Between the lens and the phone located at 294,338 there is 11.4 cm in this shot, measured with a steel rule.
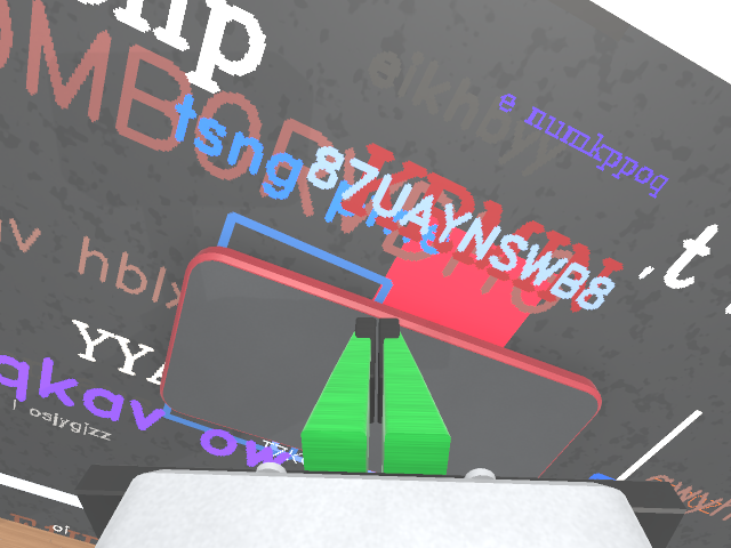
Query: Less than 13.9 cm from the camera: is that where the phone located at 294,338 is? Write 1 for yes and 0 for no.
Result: 1
